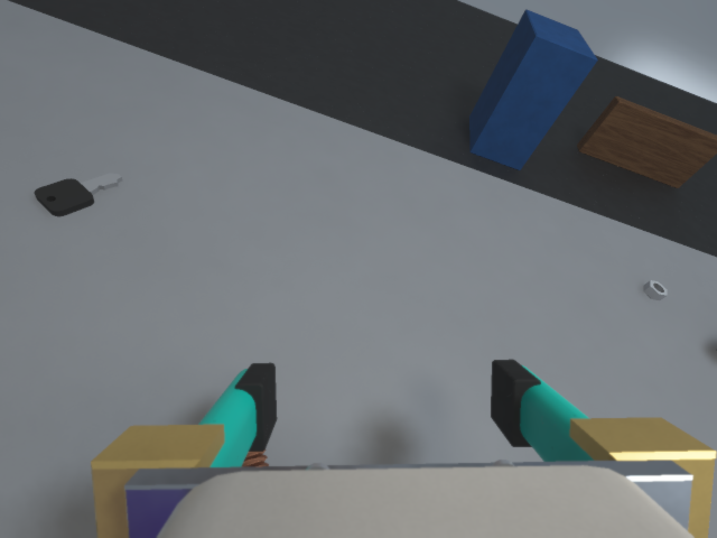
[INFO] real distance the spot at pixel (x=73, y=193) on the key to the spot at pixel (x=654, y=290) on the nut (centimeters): 37.3
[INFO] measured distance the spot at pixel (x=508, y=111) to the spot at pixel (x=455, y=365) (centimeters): 173
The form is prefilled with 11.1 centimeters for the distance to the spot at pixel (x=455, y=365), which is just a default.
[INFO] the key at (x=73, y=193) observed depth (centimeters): 20.1
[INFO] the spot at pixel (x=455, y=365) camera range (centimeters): 20.2
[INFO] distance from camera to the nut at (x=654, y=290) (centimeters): 28.2
